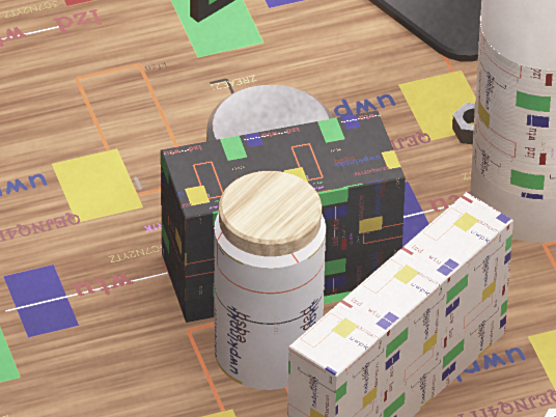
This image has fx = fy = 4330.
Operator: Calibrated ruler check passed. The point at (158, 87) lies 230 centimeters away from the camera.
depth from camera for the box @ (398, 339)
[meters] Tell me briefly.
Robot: 2.08 m.
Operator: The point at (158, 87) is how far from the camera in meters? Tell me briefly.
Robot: 2.3 m.
